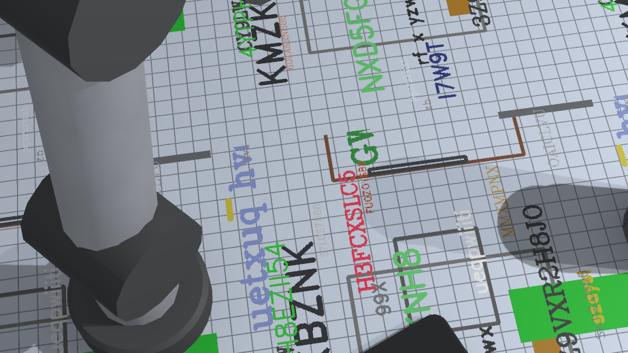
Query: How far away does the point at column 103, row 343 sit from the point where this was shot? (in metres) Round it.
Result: 0.76m.
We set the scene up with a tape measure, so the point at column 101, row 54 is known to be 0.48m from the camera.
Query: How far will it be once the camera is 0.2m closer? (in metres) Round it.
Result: 0.28m.
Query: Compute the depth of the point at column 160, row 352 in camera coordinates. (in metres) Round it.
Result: 0.76m.
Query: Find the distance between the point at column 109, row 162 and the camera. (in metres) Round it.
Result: 0.58m.
